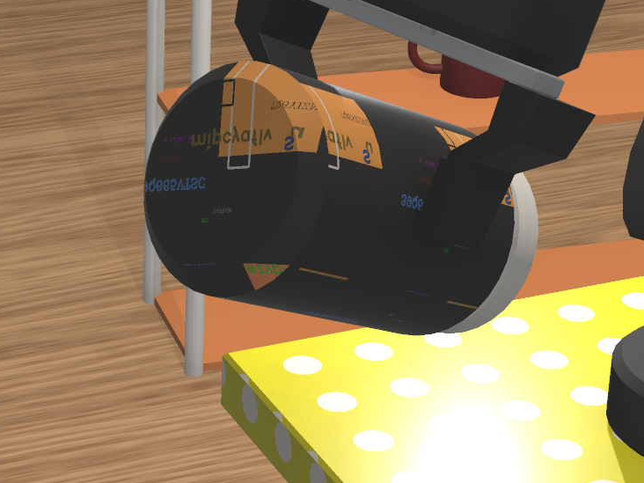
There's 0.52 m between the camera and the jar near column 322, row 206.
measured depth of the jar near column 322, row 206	0.52 m
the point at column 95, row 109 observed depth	2.36 m
